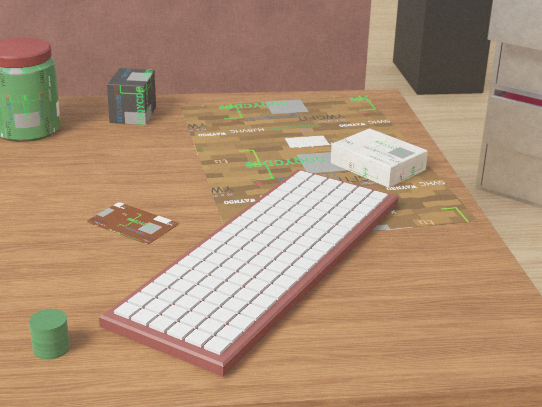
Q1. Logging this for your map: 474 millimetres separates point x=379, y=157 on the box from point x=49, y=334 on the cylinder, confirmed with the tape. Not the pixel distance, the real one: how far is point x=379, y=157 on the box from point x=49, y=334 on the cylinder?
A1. 474 millimetres.

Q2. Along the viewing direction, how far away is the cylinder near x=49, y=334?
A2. Around 732 millimetres.

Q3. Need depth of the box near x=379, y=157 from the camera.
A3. Around 1050 millimetres.

